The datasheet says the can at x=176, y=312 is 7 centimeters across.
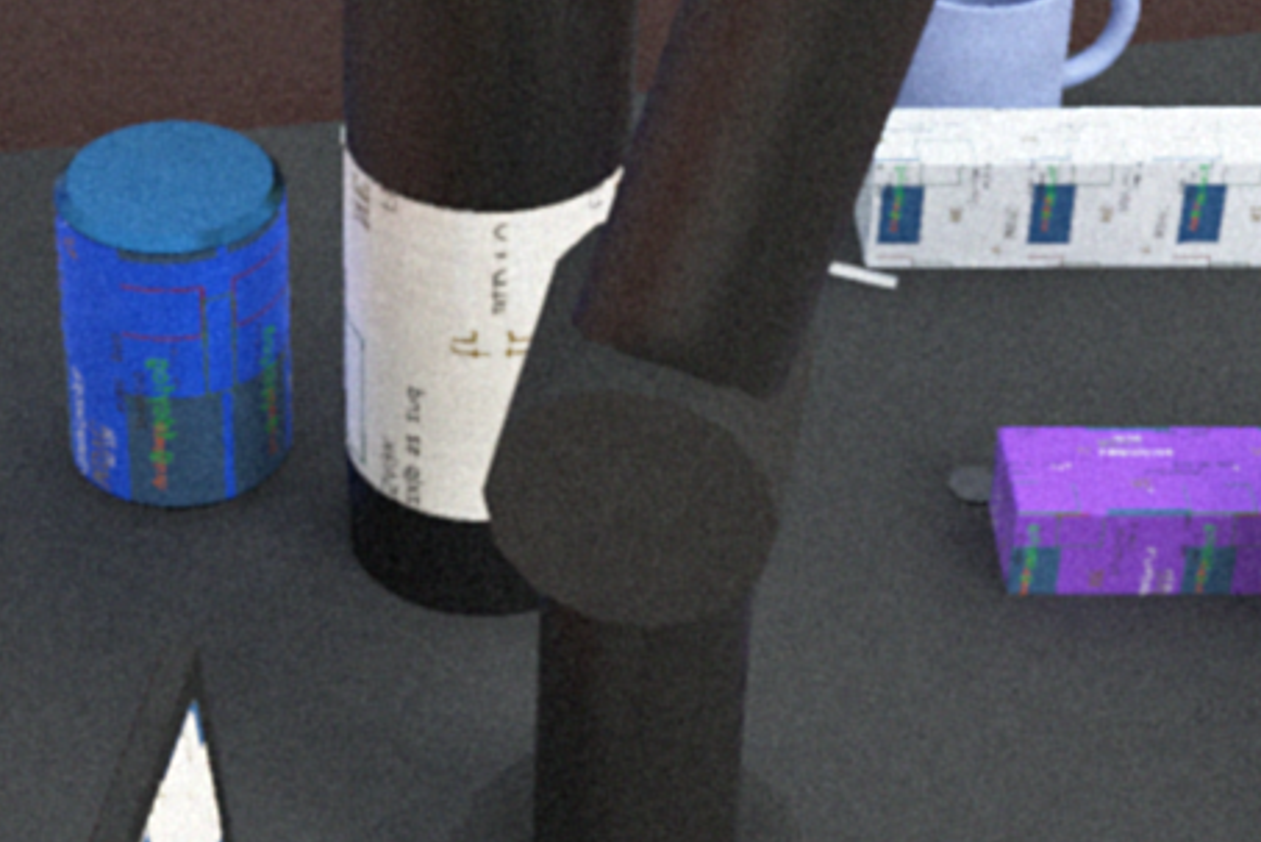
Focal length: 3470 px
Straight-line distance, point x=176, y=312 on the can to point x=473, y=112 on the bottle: 15 centimeters.
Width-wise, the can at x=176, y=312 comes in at 7 centimeters.
